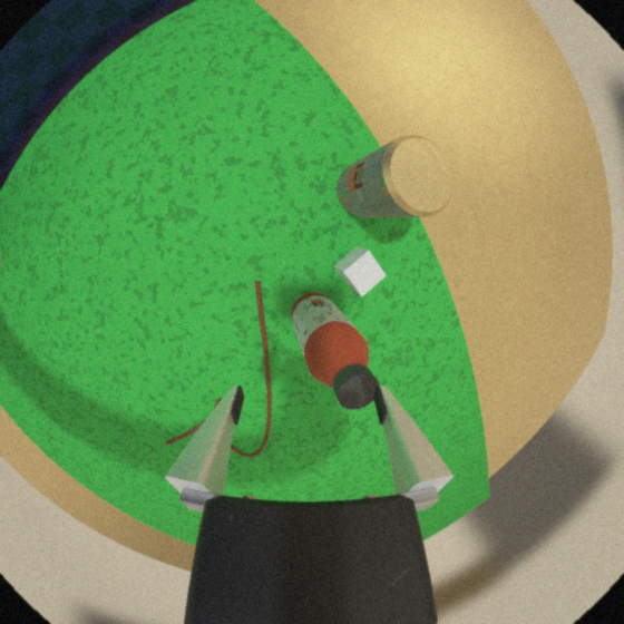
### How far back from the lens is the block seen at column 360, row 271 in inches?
10.3

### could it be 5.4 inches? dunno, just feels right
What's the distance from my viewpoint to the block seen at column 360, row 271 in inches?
10.3

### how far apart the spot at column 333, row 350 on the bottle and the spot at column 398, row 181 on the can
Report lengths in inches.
5.2

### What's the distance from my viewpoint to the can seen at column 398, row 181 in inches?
6

